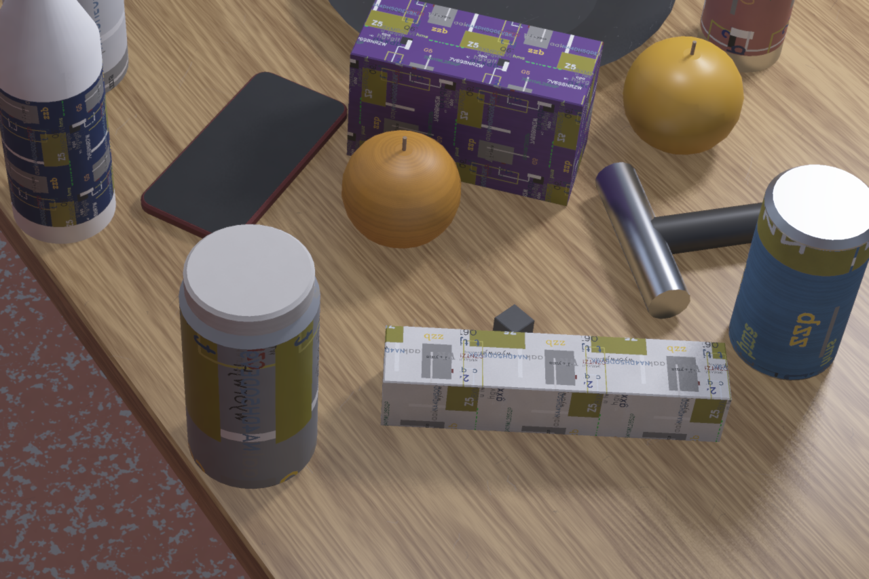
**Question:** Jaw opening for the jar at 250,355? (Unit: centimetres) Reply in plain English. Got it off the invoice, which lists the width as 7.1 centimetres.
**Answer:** In reality, the jar at 250,355 is 7.1 cm wide.

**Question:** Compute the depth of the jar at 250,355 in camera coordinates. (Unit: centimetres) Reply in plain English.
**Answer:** The camera is separated from the jar at 250,355 by 95.5 cm.

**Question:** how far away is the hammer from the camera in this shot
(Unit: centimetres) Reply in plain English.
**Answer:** The camera is separated from the hammer by 116.8 cm.

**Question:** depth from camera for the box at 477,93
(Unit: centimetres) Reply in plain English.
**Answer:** The camera sees the box at 477,93 at a depth of 116 cm.

